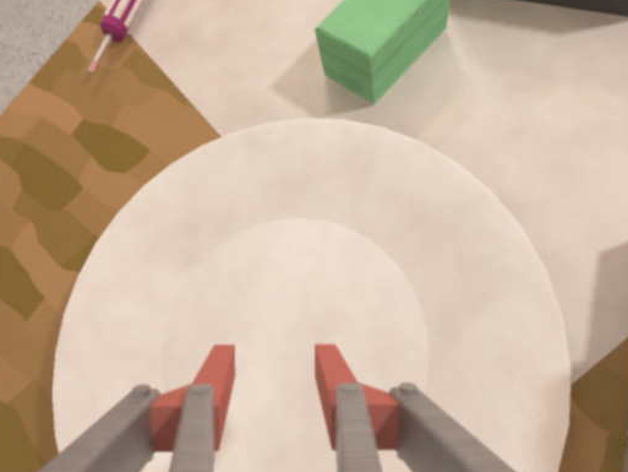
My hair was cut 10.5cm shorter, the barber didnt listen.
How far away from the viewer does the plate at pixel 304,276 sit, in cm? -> 23.5cm
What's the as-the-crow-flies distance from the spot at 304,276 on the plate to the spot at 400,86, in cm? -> 13.1cm
